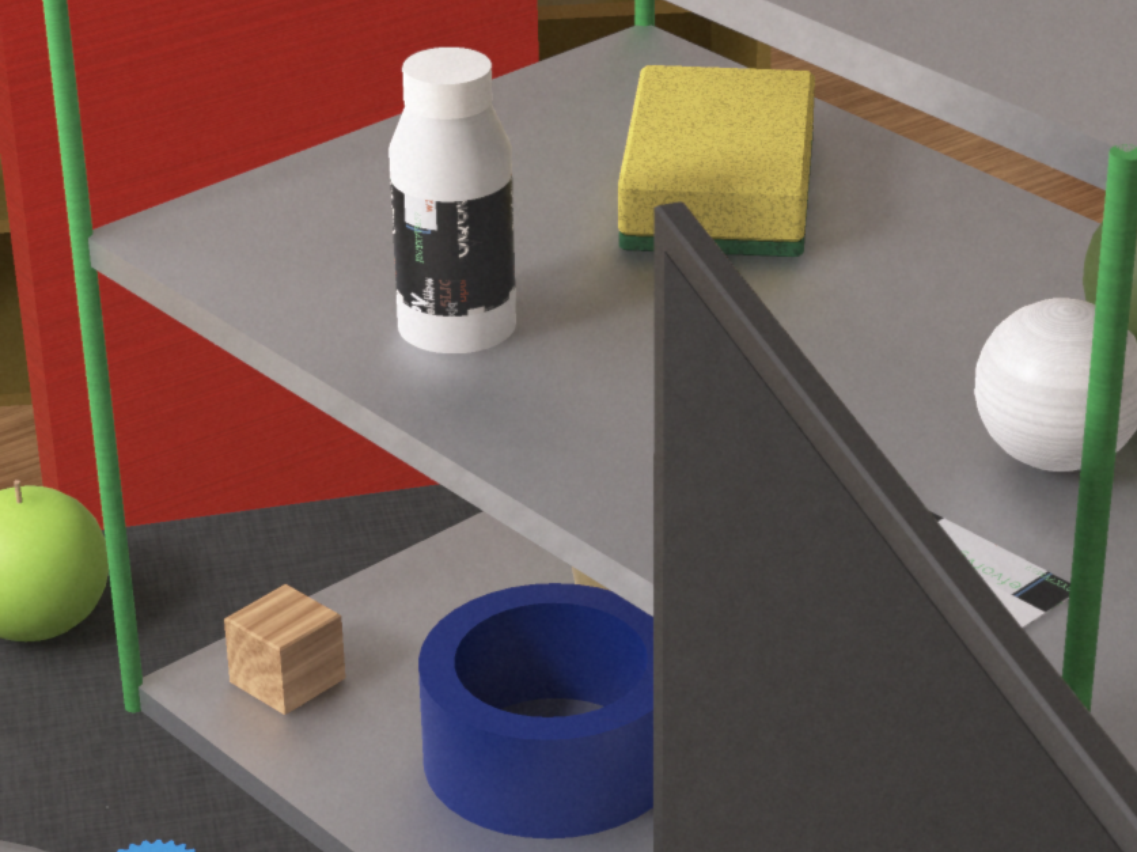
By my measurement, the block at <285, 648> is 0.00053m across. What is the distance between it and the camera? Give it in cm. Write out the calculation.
0.00053m can't be right, so I'll go by the picture.
True size: about 5.5 cm
Edge pixels: (230, 681), (342, 616)
Apparent size = sqrt((342 - 230)^2 + (681 - 616)^2) = 129 px
Focal length: about 2940 px
Depth = focal length * true size / apparent size = 2940 * 5.5 / 129 = 125.3 cm
